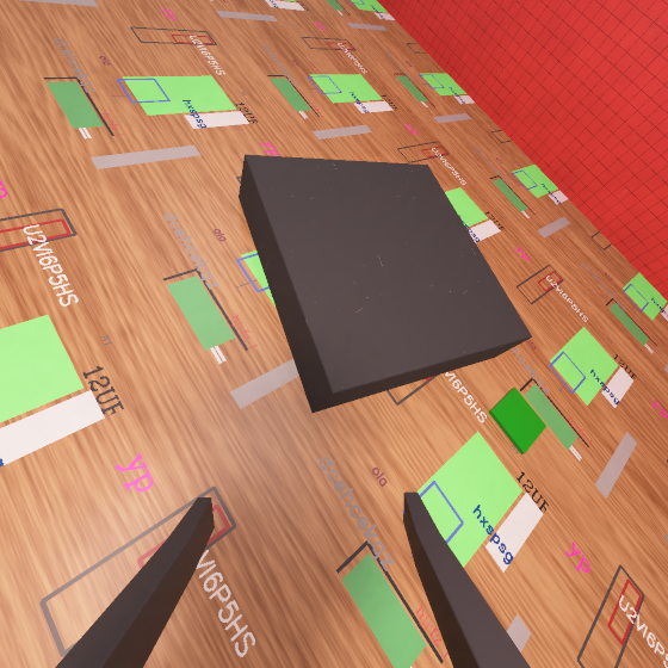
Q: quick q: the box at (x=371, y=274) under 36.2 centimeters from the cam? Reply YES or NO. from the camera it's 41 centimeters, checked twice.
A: NO
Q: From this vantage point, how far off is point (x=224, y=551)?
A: approximately 30.1 centimeters
